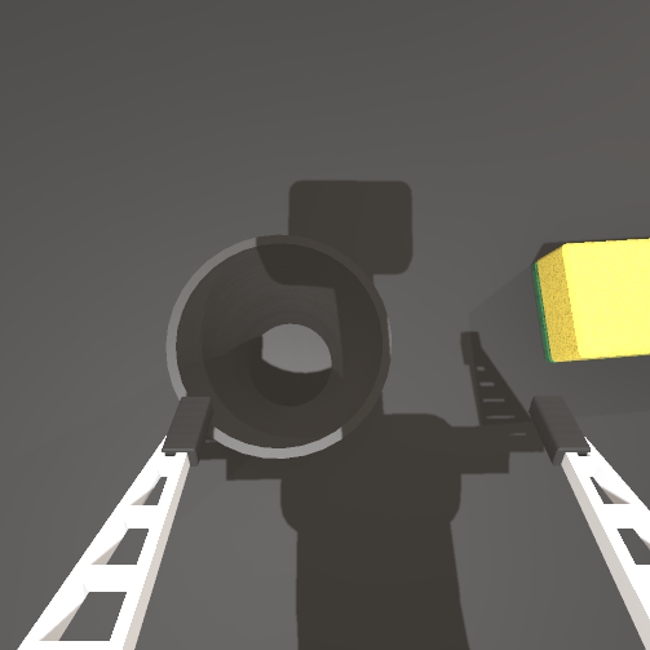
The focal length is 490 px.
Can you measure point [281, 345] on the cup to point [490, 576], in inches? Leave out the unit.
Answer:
6
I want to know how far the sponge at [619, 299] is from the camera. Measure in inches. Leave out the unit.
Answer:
10
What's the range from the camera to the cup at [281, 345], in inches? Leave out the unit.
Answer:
10
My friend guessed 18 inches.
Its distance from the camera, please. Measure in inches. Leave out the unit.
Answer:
10
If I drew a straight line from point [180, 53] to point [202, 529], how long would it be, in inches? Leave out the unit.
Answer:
11
